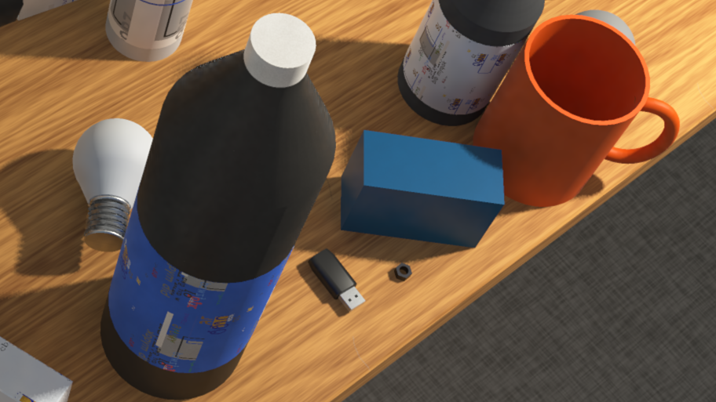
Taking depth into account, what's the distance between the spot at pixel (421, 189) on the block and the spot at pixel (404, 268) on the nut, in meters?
0.062

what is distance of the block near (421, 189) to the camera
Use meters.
1.02

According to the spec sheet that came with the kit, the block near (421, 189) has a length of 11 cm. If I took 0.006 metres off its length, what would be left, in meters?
0.104

